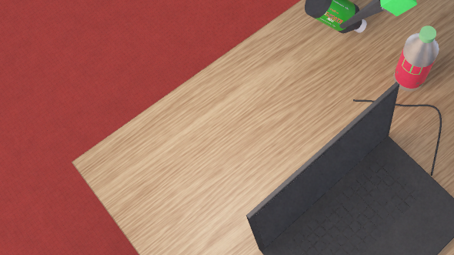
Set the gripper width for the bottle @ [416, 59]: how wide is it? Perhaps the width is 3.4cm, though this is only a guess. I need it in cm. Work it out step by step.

Depth: about 119.6 cm
Edges: (403, 51), (431, 65)
Size in pixels = sqrt((431 - 403)^2 + (65 - 51)^2) = 31 px
Focal length: about 620 px
Physical size = depth * size in pixels / focal length = 119.6 * 31 / 620 = 6.0 cm
